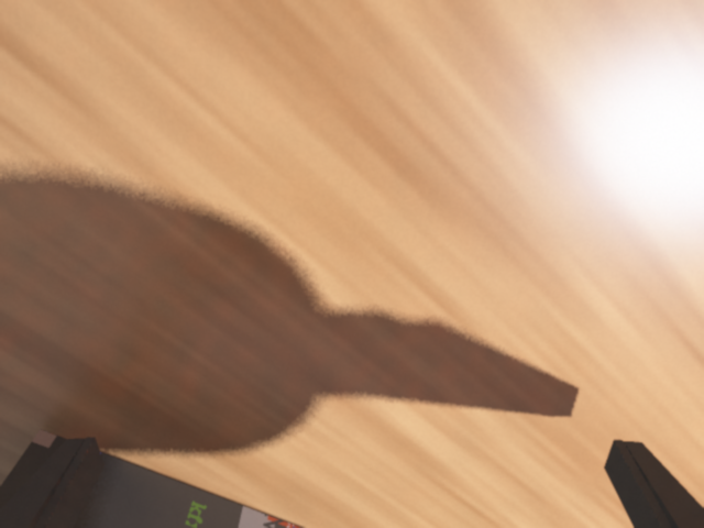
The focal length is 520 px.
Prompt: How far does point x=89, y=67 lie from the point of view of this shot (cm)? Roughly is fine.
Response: Approximately 9 cm

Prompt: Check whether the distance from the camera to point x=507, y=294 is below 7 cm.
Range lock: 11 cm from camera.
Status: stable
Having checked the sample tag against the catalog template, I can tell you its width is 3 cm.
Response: Nope

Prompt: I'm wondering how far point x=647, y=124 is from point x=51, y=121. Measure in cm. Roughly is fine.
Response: Approximately 11 cm

